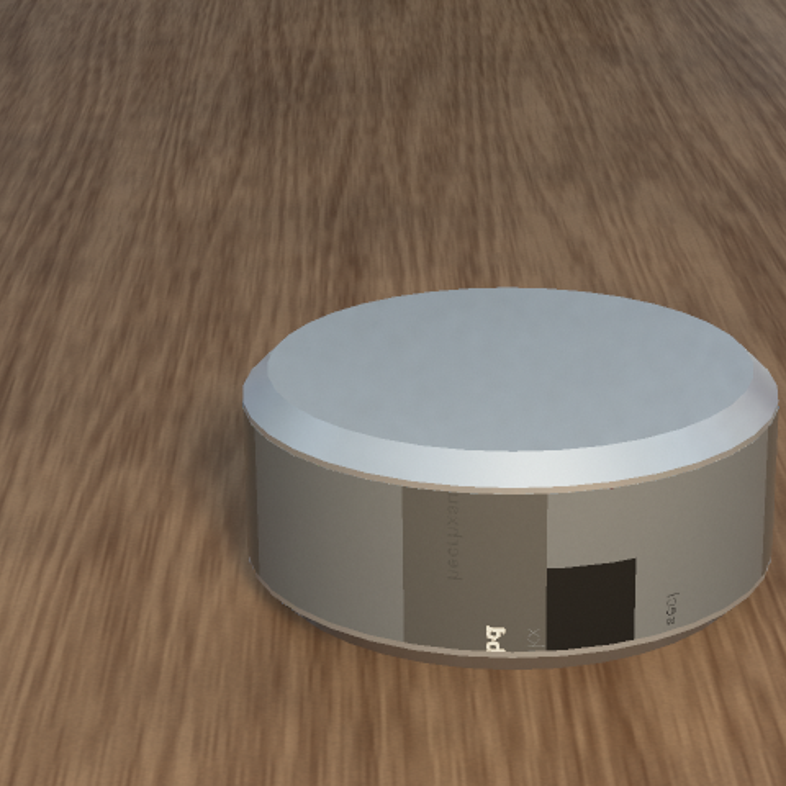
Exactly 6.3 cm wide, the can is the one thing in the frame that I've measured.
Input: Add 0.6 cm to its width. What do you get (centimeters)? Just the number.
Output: 6.9
